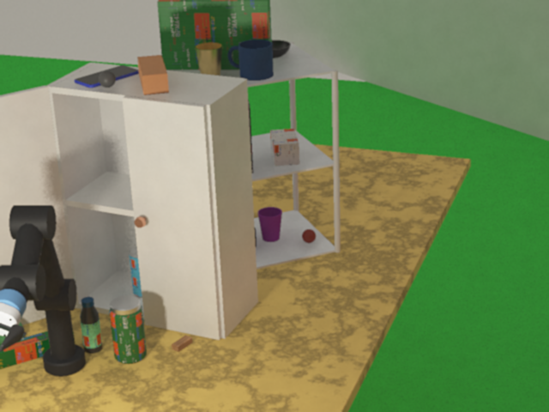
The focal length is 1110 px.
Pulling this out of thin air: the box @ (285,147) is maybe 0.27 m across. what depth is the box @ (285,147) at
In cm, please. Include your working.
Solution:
Real span ≈ 7.4 cm
Edge pixels: (271, 148), (299, 146)
Apparent span = √((299 - 271)² + (148 - 146)²) = 28 px
Depth = focal length · real span / apparent span = 1110 · 7.4 / 28 = 293.4 cm
